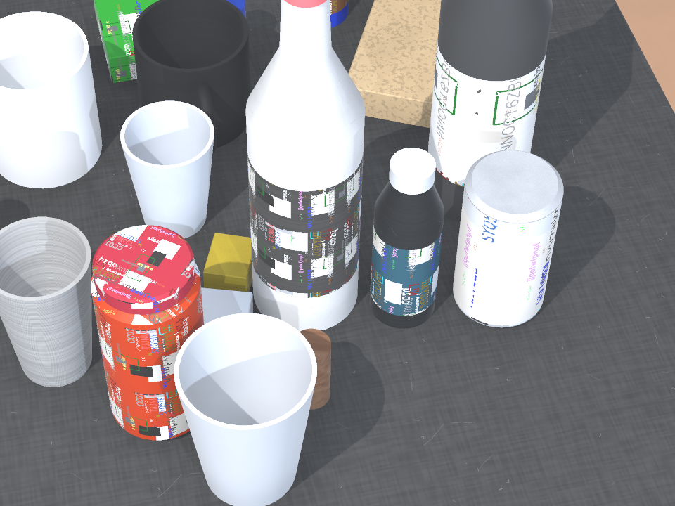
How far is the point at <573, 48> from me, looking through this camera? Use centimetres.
131.3

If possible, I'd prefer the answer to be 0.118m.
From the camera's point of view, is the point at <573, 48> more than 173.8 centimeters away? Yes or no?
no

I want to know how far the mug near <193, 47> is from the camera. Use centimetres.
126

